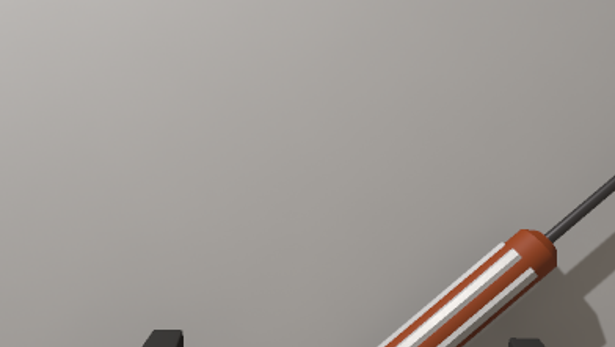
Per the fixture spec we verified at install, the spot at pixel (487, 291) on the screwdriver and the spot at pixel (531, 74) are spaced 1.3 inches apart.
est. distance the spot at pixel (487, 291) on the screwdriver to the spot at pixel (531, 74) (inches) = 1.3
